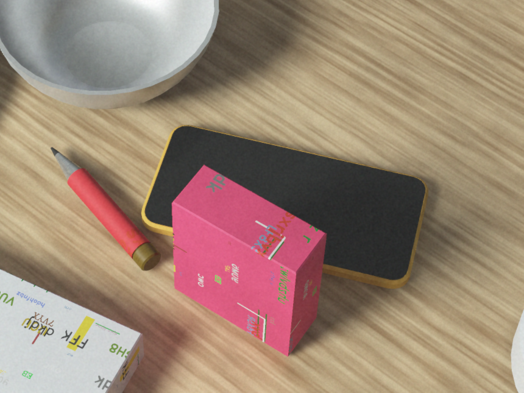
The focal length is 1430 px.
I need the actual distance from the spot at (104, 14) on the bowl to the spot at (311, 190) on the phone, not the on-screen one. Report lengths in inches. 7.6 inches or so.
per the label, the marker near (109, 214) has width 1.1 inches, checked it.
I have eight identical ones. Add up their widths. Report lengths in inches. That comes to 8.8 inches.
